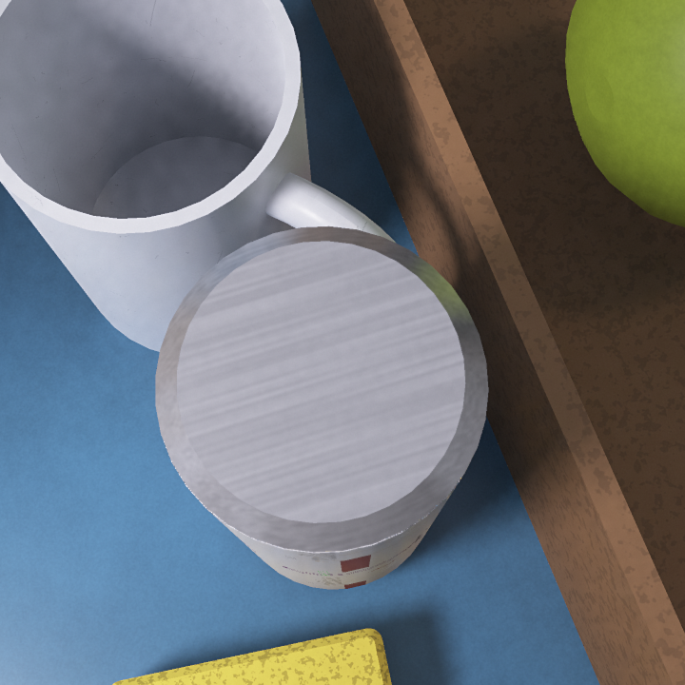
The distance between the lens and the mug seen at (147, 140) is 32.7cm.
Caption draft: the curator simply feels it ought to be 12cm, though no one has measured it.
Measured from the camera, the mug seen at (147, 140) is 32.7cm away.
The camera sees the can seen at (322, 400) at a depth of 18.1cm.
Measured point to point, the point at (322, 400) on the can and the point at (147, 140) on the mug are 16.9cm apart.
